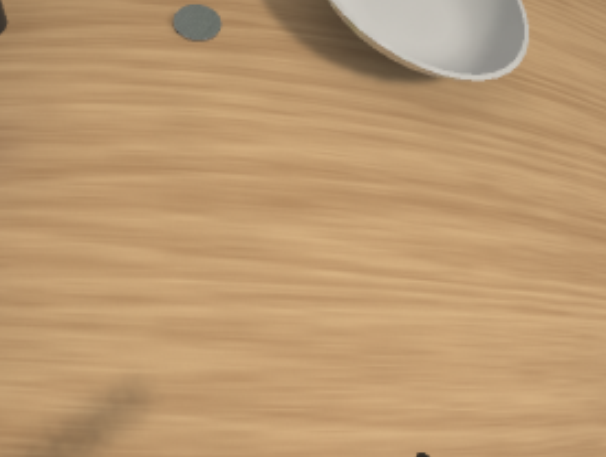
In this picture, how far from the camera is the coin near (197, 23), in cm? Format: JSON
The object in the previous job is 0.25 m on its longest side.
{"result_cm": 24.5}

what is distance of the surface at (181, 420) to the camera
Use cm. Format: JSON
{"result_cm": 19}

